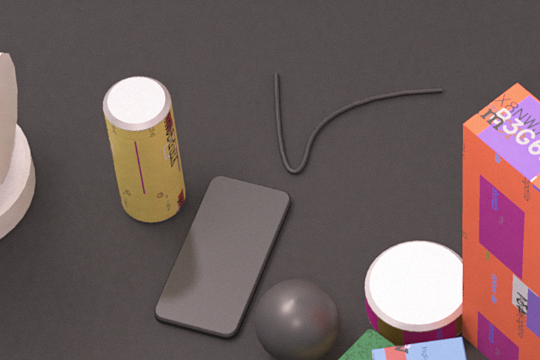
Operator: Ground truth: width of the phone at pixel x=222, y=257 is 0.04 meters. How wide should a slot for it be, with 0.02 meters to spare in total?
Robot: 0.06 meters.
